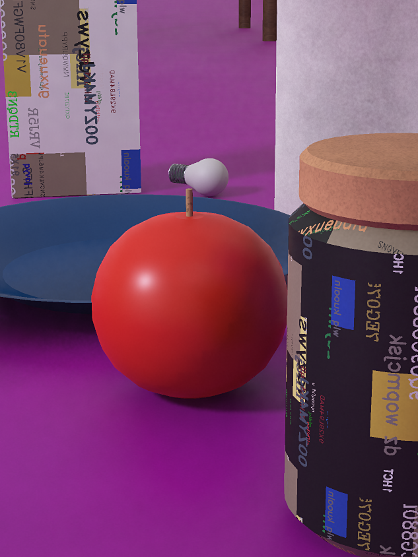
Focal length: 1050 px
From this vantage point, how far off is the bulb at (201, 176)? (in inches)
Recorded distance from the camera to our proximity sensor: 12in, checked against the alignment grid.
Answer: 28.3
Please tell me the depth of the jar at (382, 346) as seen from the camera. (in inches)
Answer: 10.5
